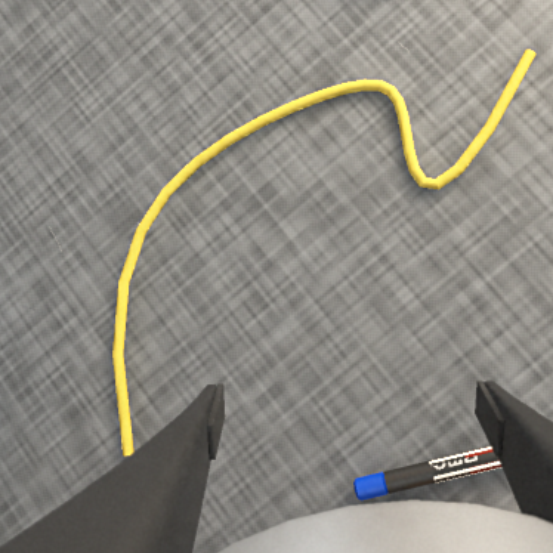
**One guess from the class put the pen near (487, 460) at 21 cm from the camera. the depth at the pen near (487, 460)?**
23.5 cm.

